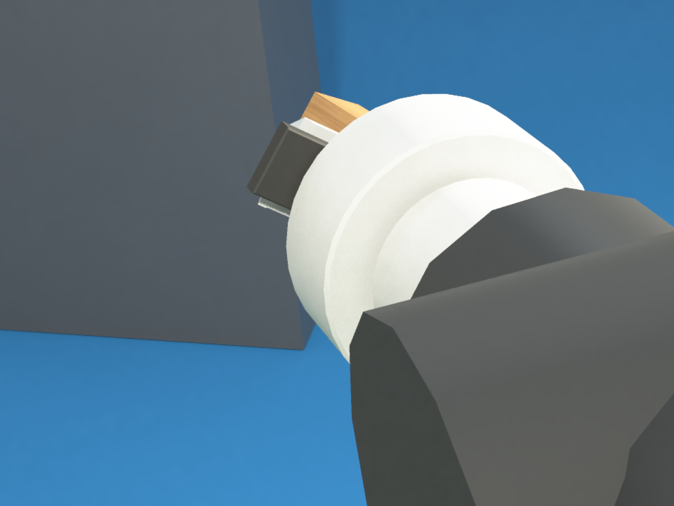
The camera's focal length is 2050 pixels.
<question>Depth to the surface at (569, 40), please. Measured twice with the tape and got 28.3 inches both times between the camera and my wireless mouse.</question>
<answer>109 inches.</answer>
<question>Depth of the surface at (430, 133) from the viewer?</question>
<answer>19.3 inches.</answer>
